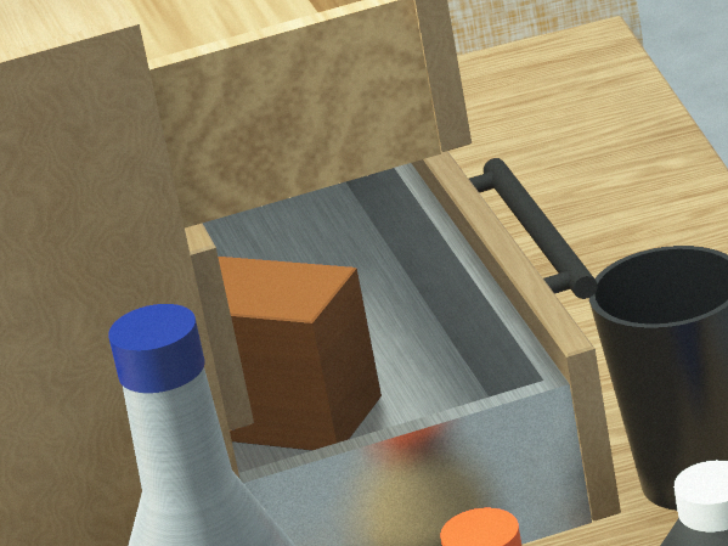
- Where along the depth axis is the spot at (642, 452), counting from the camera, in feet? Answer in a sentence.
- The spot at (642, 452) is at a depth of 5 ft.
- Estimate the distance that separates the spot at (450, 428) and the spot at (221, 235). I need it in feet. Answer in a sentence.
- The direct distance between the spot at (450, 428) and the spot at (221, 235) works out to 1.1 ft.
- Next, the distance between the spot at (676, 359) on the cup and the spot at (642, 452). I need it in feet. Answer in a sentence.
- The 3D distance between the spot at (676, 359) on the cup and the spot at (642, 452) comes to 0.2 ft.
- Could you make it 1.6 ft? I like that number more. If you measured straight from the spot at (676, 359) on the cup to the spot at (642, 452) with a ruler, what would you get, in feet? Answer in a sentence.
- Taking depth into account, the spot at (676, 359) on the cup and the spot at (642, 452) are 0.2 ft apart.
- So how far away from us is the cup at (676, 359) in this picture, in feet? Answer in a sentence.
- Seen from the camera, the cup at (676, 359) lies at a depth of 4.8 ft.
